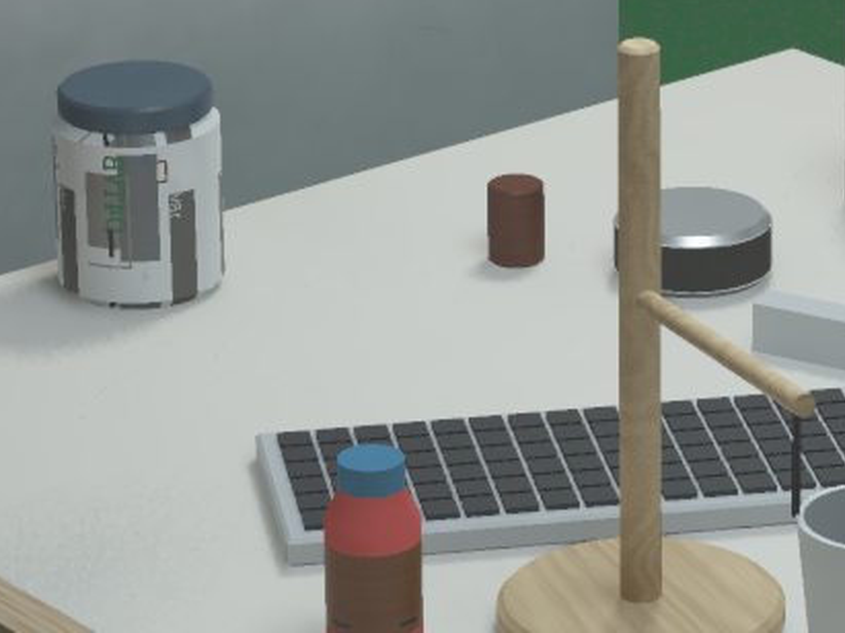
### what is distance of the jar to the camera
2.47 metres

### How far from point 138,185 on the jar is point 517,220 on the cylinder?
0.21 metres

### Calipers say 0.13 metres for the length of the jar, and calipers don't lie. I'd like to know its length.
0.13 metres

